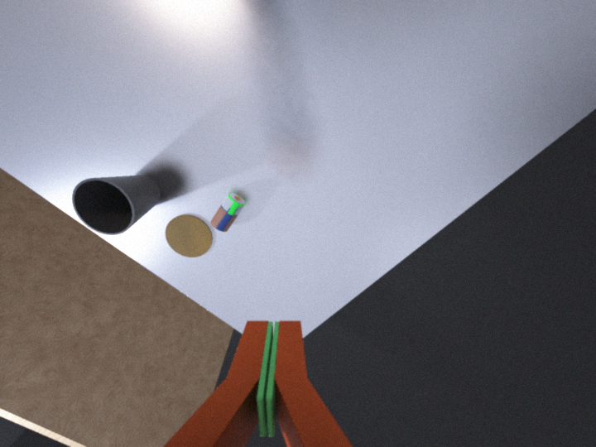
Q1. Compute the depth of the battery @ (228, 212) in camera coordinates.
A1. about 39.7 centimeters

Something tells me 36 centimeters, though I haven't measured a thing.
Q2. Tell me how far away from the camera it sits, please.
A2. about 39.7 centimeters

